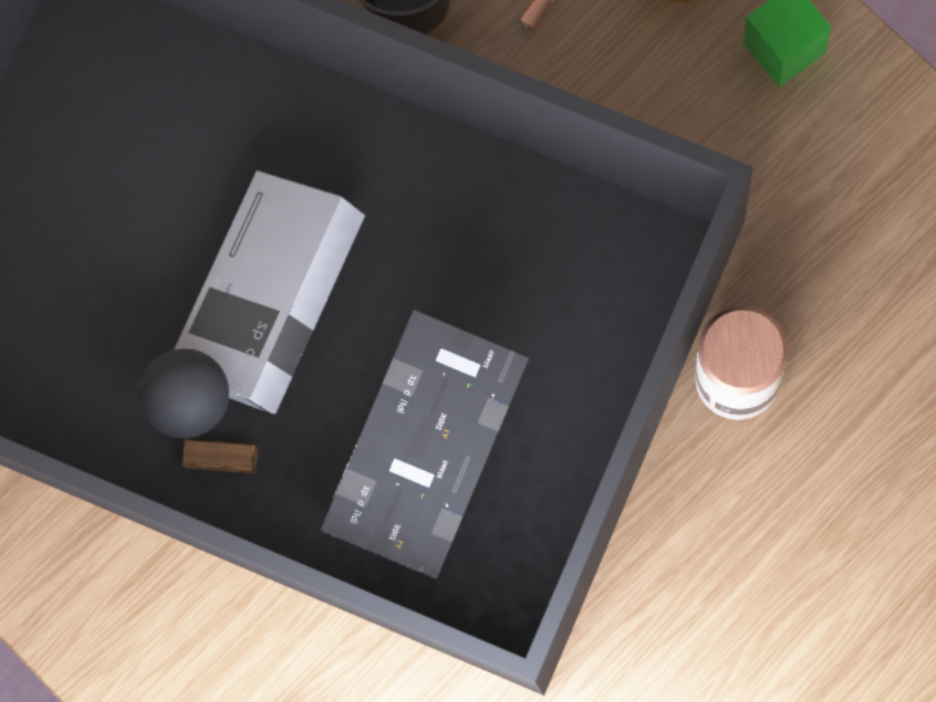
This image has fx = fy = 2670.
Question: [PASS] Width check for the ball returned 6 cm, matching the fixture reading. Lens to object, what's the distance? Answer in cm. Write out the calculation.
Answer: Real size: about 6.0 cm (your figure)
Edge pixels: (152, 424), (215, 362)
Apparent size = sqrt((215 - 152)^2 + (424 - 362)^2) = 88 px
Distance from the camera = focal length * real size / apparent size = 2670 * 6.0 / 88 = 182.0 cm
